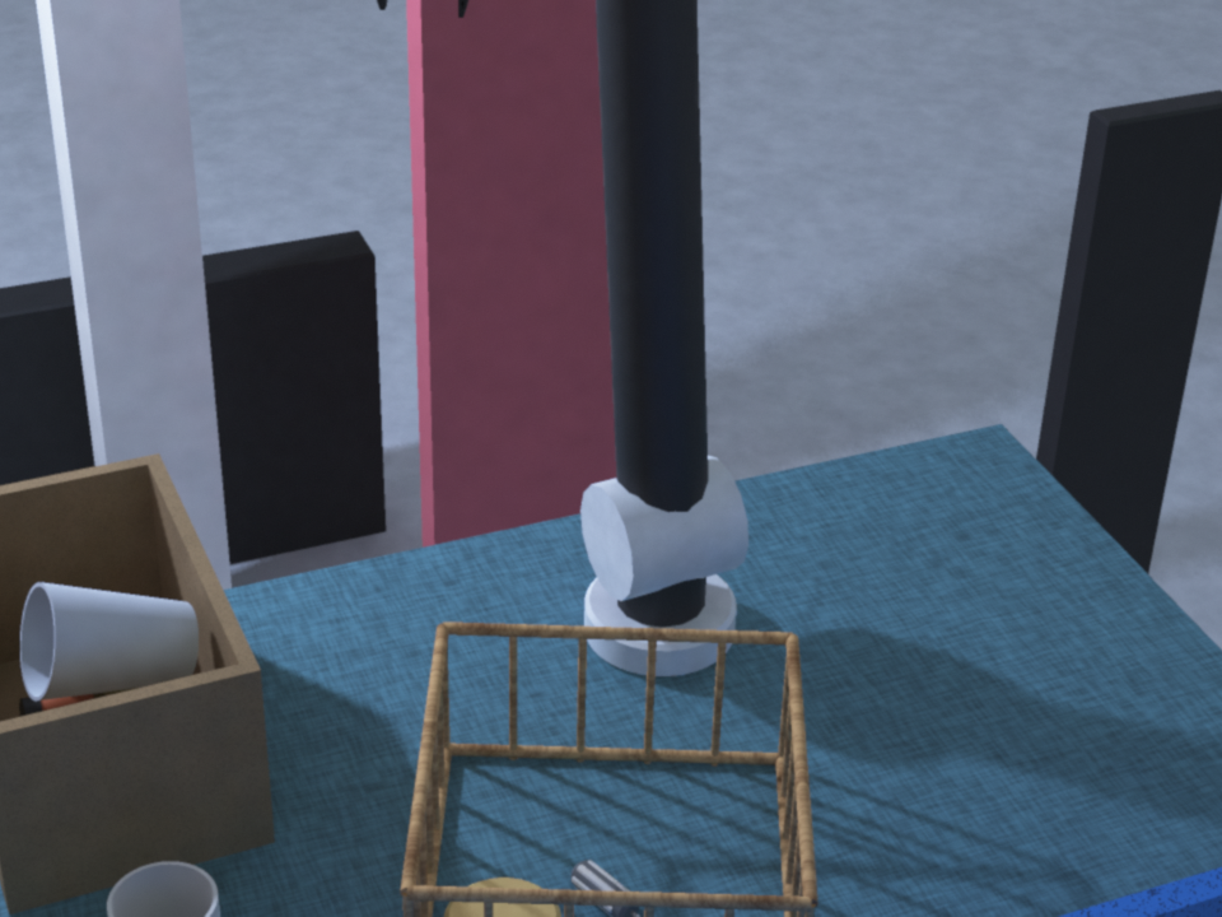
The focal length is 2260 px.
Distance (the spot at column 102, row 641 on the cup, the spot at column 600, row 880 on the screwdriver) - 0.4 m
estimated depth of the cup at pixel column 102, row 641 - 1.7 m
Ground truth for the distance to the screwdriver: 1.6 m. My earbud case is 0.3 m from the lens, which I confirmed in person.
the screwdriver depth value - 1.6 m
